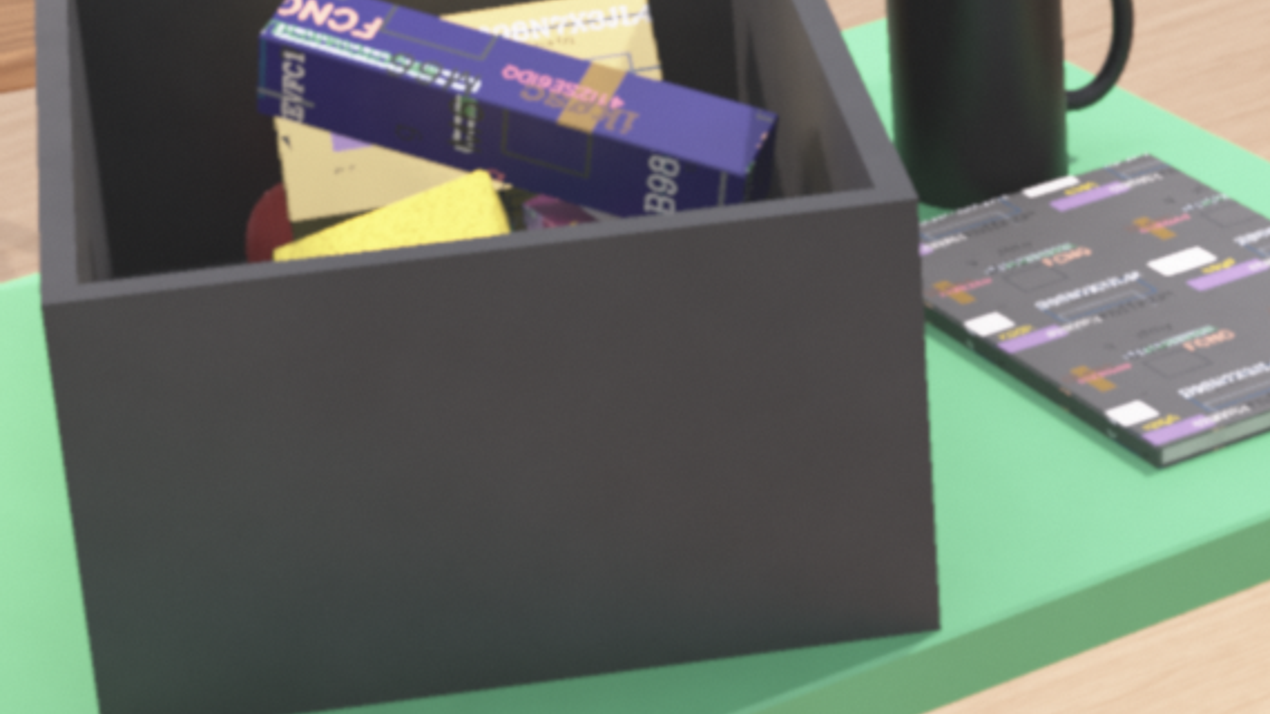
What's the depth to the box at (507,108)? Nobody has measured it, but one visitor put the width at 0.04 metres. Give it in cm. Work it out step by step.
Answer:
Actual size: about 5.3 cm
Endpoints: (495, 179), (534, 44)
Size in pixels = sqrt((534 - 495)^2 + (179 - 44)^2) = 141 px
Focal length: about 4550 px
Distance from the camera = focal length * actual size / size in pixels = 4550 * 5.3 / 141 = 171.0 cm
